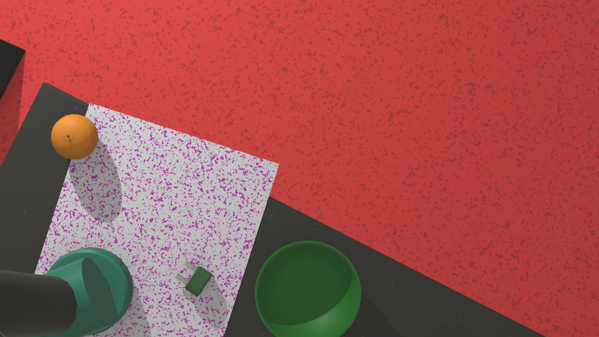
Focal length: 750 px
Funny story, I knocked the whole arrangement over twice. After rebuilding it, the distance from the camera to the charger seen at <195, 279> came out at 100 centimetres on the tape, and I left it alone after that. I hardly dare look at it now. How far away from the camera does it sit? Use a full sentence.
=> The camera sees the charger seen at <195, 279> at a depth of 100 centimetres.
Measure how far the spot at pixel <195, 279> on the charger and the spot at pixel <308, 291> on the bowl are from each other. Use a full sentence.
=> Taking depth into account, the spot at pixel <195, 279> on the charger and the spot at pixel <308, 291> on the bowl are 15.3 centimetres apart.
